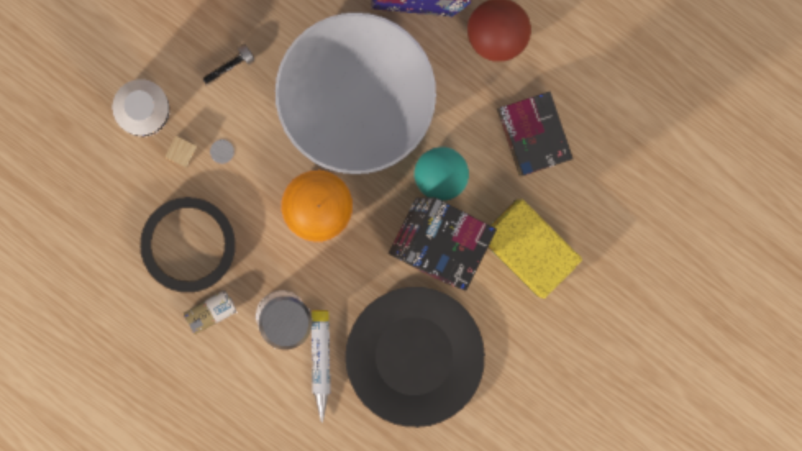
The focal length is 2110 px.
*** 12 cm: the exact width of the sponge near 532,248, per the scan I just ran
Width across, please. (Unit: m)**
0.12 m

